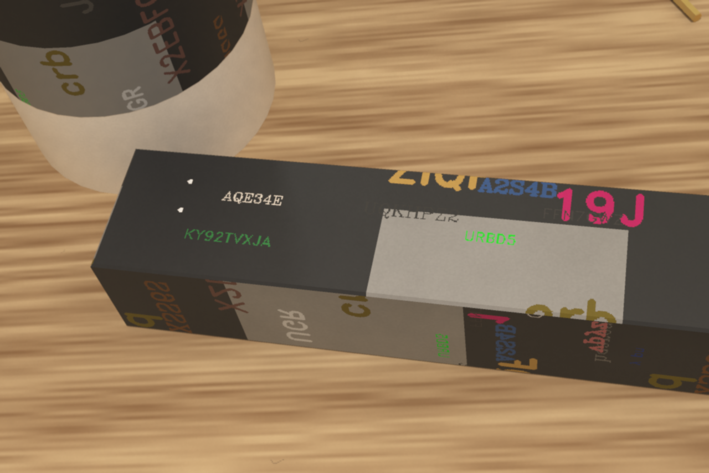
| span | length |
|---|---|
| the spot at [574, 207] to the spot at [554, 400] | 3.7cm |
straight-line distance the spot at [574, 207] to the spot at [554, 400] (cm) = 3.7
